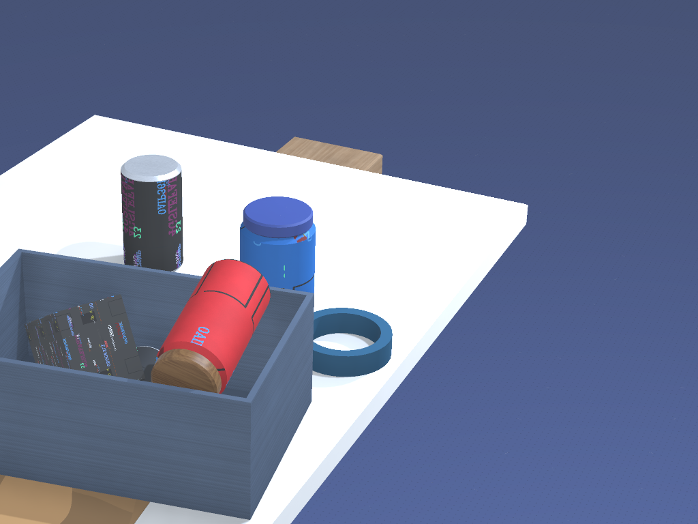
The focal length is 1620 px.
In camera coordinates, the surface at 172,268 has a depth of 1.8 m.
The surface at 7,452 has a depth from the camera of 1.44 m.
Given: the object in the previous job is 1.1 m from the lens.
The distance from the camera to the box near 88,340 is 1.45 m.
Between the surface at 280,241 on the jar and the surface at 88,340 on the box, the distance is 0.28 m.
